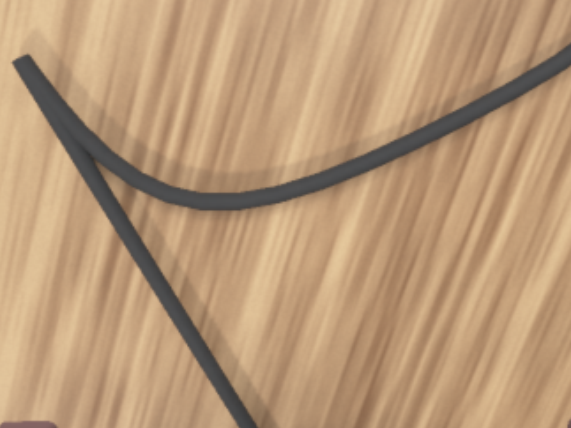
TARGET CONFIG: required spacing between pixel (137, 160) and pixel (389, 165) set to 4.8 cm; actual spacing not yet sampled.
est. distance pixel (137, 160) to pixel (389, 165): 6.2 cm
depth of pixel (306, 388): 18.1 cm
